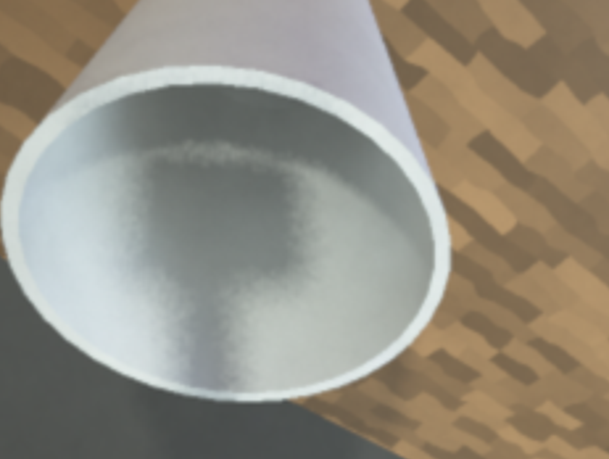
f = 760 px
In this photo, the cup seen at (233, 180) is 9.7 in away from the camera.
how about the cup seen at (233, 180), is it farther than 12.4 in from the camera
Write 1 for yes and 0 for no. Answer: 0
